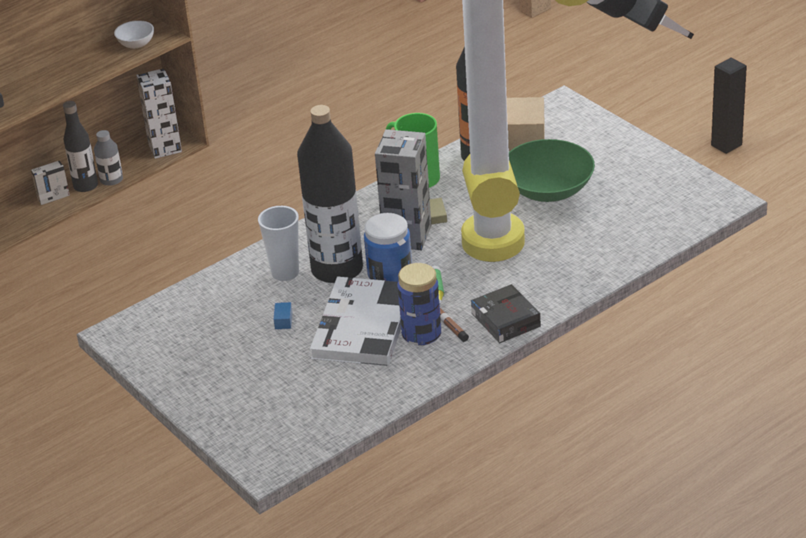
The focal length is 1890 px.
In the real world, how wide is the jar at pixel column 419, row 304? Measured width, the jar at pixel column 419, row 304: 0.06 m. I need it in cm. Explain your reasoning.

Actual size = 6.0 cm (as stated)
No estimate is needed, so the answer is 6.0 cm.
